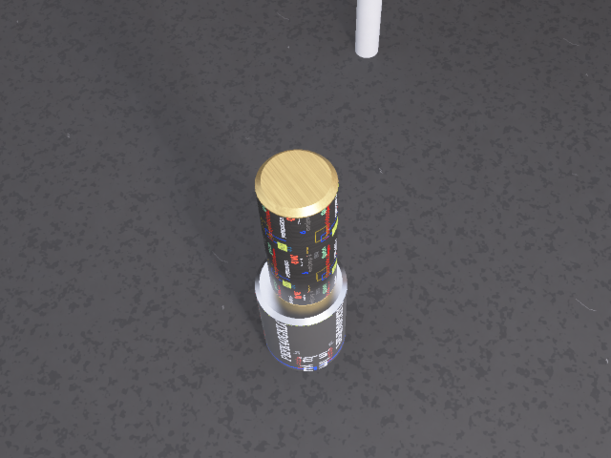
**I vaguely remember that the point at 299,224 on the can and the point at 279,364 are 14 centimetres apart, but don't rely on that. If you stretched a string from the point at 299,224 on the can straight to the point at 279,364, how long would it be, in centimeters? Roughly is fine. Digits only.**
23

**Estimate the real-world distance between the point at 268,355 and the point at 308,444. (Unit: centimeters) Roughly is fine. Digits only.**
9

